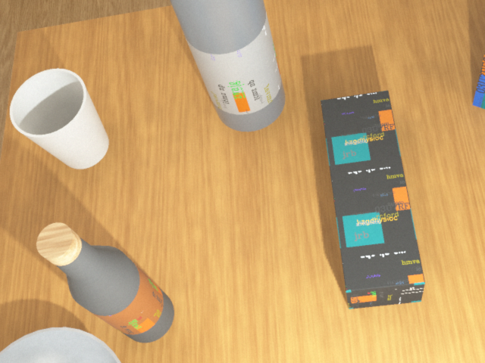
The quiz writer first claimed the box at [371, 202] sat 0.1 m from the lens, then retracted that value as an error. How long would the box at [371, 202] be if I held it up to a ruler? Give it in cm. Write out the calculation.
Depth ≈ 67.9 cm
Edges: (356, 95), (388, 305)
Apparent size = √((388 - 356)² + (305 - 95)²) = 212 px
Focal length ≈ 650 px
Actual size = depth × apparent size / focal length = 67.9 × 212 / 650 = 22.1 cm
